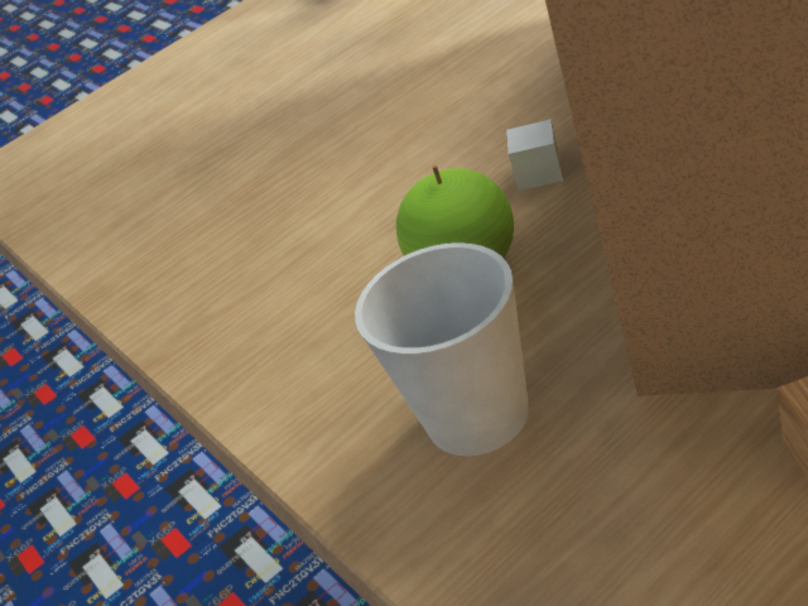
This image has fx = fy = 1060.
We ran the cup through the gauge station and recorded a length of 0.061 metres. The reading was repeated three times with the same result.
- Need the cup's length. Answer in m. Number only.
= 0.061
